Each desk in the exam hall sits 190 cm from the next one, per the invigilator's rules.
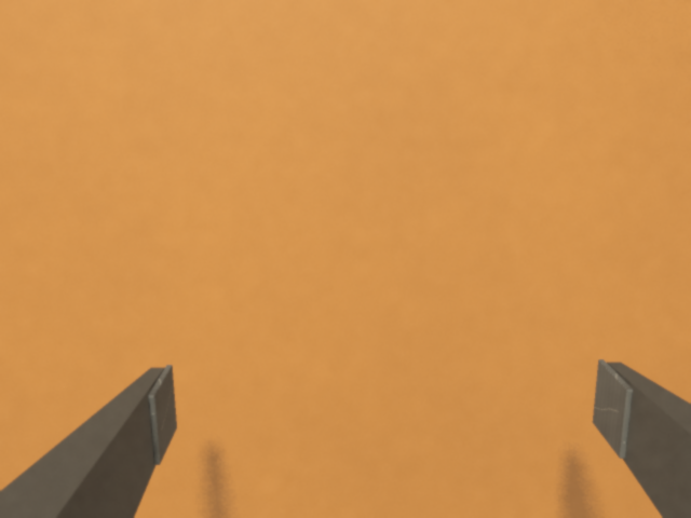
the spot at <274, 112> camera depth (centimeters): 15.5
